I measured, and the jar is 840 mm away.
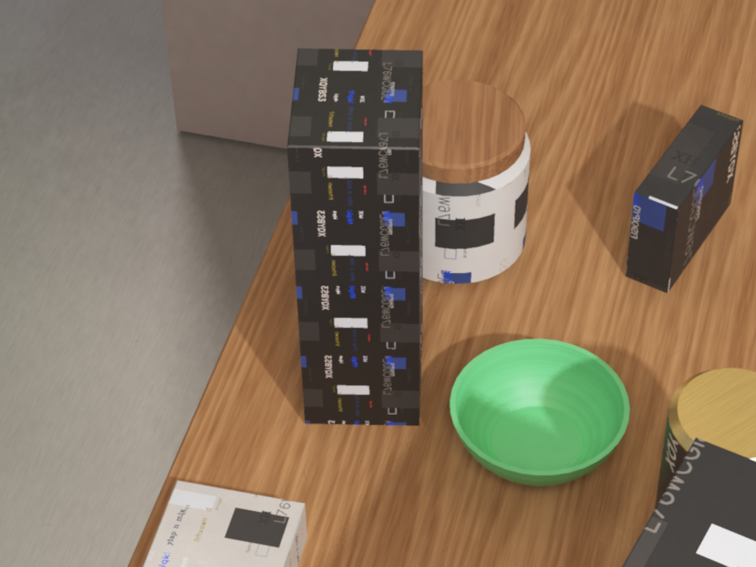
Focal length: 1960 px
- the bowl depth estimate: 830 mm.
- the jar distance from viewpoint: 840 mm.
